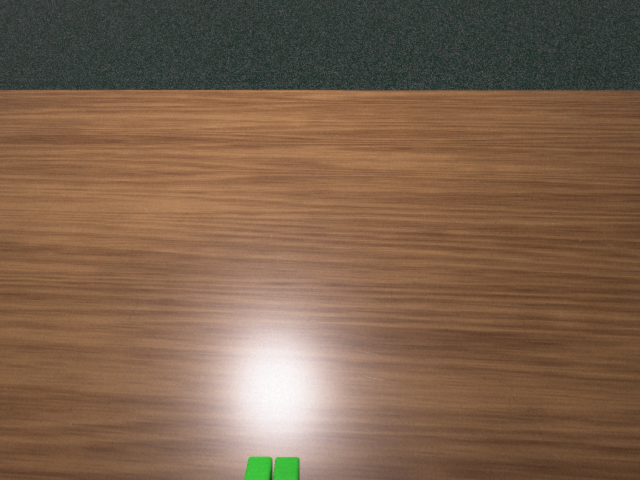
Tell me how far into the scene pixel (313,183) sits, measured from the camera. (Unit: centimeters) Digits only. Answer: 35.7
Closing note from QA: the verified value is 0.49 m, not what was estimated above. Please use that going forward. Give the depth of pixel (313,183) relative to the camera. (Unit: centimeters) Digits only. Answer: 49
